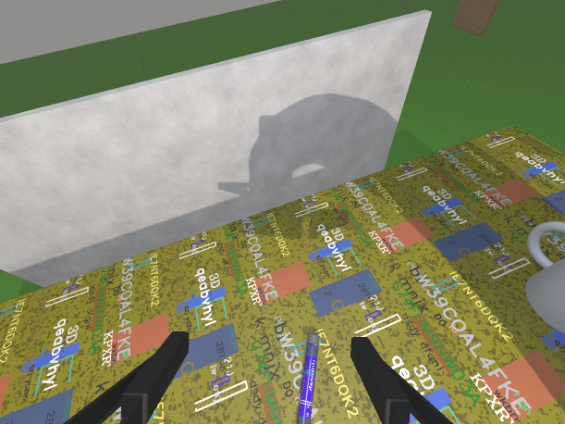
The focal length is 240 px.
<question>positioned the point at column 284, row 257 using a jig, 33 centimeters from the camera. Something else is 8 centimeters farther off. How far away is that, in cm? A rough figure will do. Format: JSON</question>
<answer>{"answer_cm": 41}</answer>
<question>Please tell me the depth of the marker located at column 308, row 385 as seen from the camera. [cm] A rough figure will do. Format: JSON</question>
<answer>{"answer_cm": 23}</answer>
